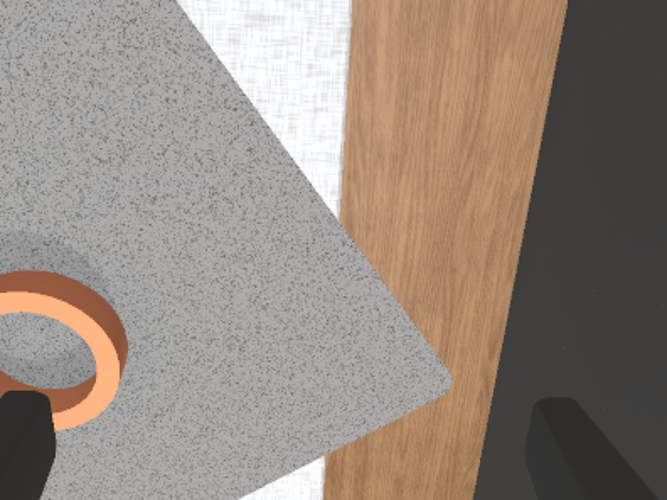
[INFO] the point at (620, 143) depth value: 83.5 centimetres
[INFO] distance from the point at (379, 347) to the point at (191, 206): 14.9 centimetres
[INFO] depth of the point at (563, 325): 99.6 centimetres
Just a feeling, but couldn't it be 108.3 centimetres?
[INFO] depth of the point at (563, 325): 99.6 centimetres
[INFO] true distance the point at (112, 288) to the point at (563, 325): 69.9 centimetres
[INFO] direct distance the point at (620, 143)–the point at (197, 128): 58.1 centimetres
